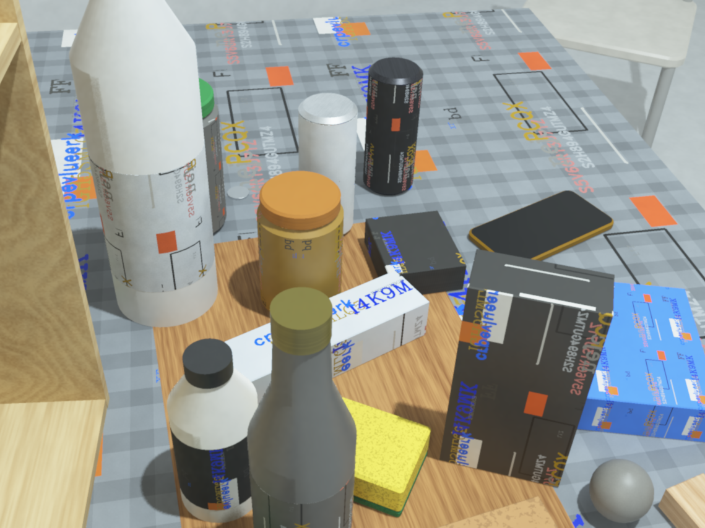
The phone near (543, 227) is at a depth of 828 mm.
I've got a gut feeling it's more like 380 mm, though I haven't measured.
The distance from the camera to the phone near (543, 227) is 828 mm.
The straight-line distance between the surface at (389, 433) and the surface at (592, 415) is 159 mm.
